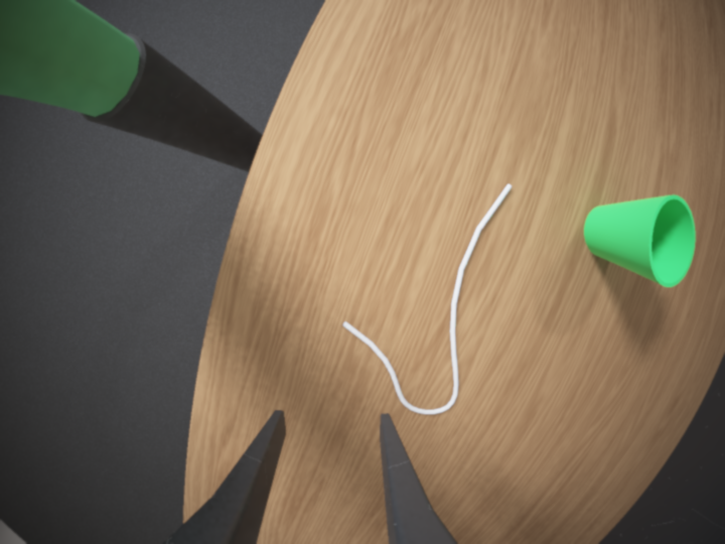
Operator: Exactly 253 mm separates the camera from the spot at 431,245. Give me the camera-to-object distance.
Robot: 253 mm.
